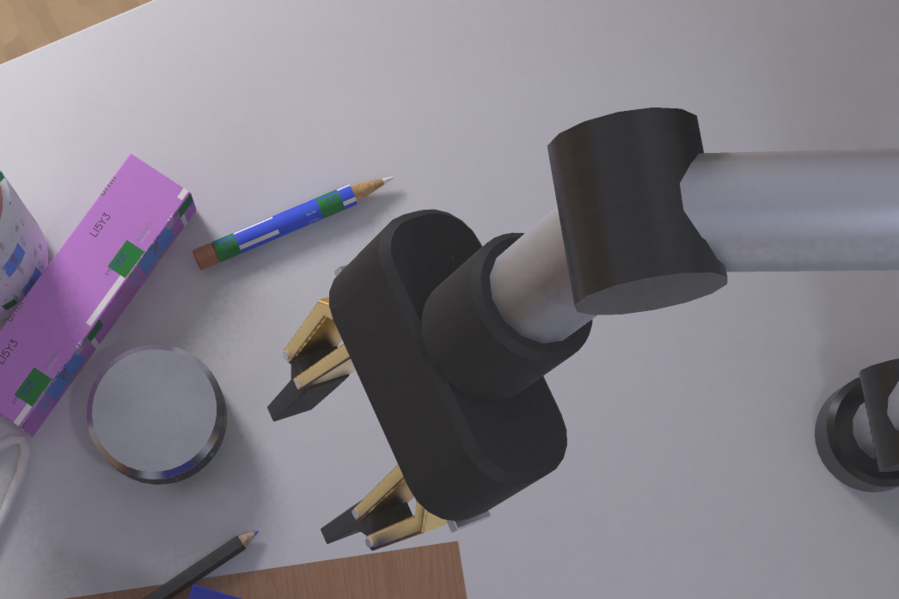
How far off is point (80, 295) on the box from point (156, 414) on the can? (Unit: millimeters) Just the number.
90

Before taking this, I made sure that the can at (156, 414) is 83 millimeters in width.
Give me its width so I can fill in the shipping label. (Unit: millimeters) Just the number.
83

